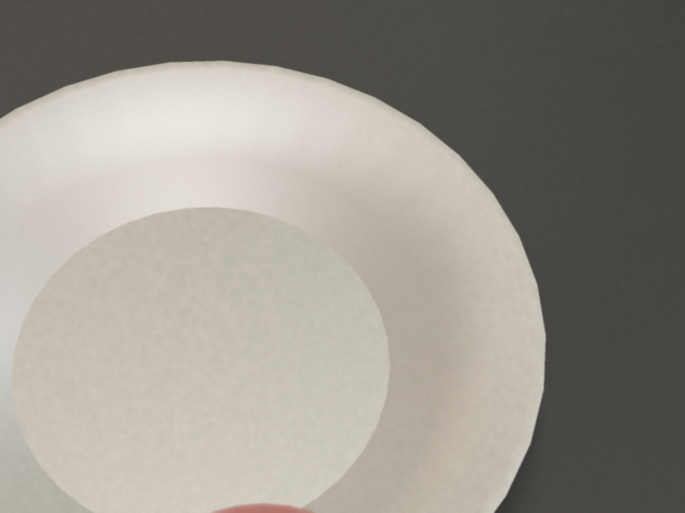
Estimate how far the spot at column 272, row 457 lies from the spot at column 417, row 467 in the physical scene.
about 1.4in
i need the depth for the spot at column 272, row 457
about 13in
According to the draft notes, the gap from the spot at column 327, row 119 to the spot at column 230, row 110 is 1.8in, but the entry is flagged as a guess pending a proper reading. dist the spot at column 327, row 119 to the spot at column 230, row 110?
about 1.1in
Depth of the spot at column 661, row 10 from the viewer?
about 16.6in
